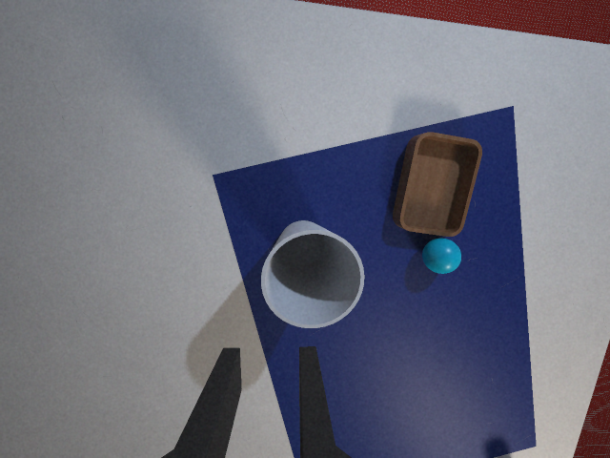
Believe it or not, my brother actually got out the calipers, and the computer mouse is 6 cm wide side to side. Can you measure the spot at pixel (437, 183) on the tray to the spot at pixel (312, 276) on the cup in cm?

18

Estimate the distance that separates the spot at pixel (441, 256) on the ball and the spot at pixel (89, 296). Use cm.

39

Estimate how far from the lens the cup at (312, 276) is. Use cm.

30

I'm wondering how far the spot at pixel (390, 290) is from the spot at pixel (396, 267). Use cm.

3

